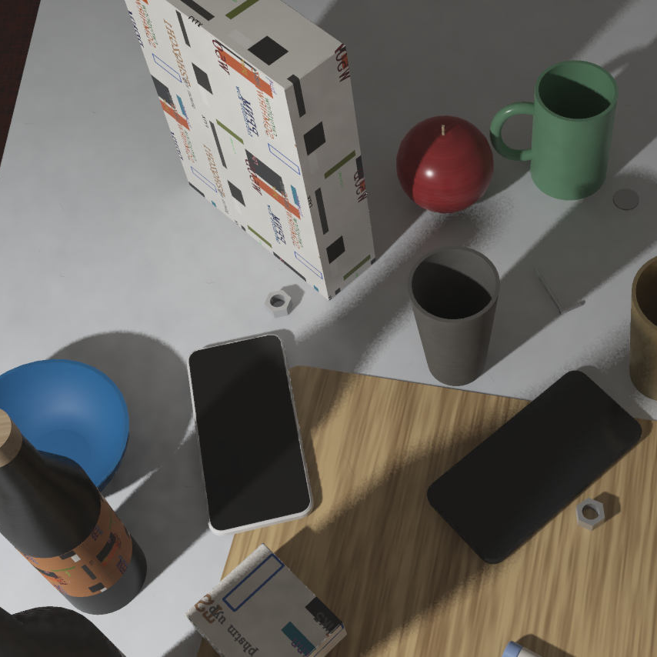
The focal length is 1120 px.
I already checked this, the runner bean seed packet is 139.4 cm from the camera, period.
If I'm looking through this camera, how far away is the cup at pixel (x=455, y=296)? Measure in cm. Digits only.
85.9
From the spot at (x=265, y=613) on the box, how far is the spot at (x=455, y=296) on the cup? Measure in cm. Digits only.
27.3
